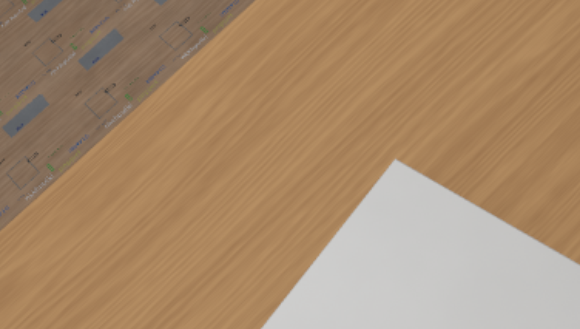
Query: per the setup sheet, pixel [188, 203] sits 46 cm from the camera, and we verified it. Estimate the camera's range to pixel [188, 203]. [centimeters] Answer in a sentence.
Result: The camera sees pixel [188, 203] at a depth of 46 cm.
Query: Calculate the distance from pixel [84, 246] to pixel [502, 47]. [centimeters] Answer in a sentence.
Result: The segment joining pixel [84, 246] and pixel [502, 47] has a length of 28.6 cm.
